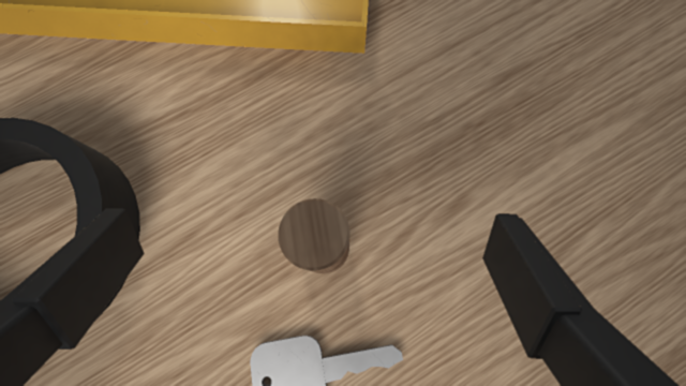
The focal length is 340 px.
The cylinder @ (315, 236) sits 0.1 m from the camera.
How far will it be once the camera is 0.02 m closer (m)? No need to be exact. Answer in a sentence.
That would be 0.08 m.
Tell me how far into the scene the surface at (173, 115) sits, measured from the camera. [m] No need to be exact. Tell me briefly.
0.16 m from the camera.
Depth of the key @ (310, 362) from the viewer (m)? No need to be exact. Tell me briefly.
0.13 m from the camera.
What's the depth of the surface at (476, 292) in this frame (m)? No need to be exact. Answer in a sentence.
The depth is 0.14 m.
